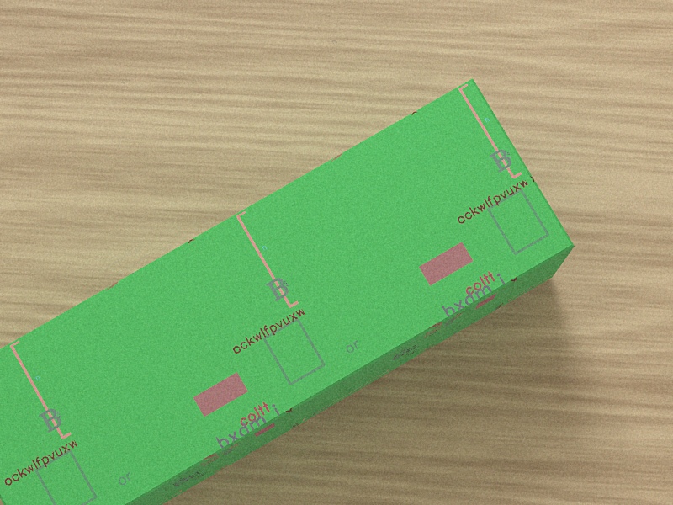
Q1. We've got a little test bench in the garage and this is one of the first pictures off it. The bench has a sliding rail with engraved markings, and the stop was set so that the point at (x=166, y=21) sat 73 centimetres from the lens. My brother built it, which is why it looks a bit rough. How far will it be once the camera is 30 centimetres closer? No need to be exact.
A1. 43 centimetres.

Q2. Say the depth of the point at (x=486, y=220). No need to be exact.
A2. ~64 centimetres.

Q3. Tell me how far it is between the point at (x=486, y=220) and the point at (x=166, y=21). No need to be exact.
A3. ~16 centimetres.

